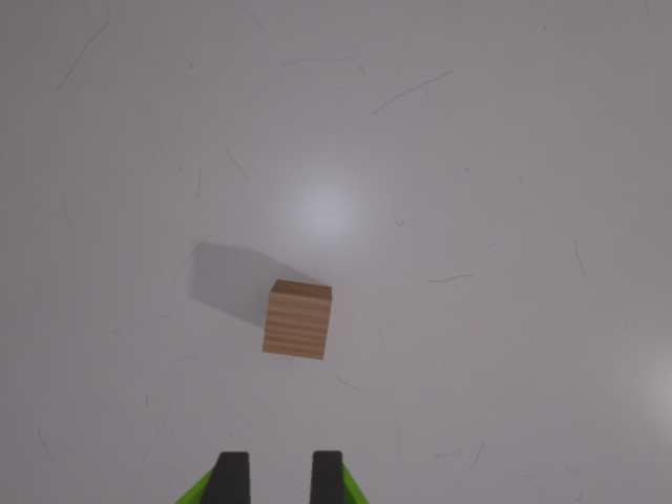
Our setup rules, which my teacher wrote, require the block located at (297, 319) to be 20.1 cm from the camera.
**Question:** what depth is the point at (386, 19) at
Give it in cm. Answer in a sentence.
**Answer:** In camera coordinates, the point at (386, 19) has a depth of 21.5 cm.

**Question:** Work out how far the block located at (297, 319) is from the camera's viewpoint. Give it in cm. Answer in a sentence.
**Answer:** The block located at (297, 319) has a depth from the camera of 20.6 cm.

